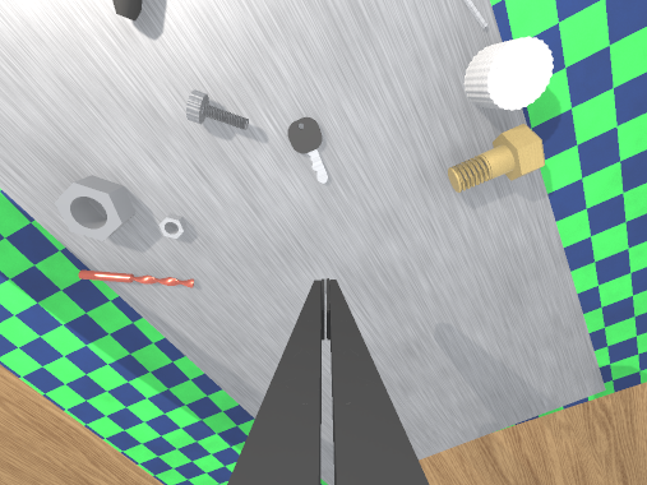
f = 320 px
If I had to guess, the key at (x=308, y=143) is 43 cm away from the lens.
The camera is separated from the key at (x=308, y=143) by 22.3 cm.
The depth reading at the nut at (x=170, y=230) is 24.9 cm.
